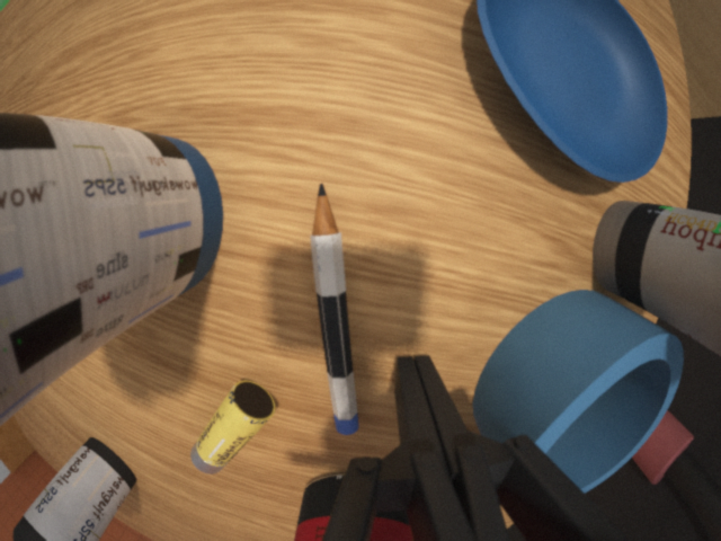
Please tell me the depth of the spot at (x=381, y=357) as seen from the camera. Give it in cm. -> Depth: 11 cm.
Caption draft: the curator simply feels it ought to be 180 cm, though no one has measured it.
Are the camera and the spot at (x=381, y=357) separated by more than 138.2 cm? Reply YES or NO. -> NO
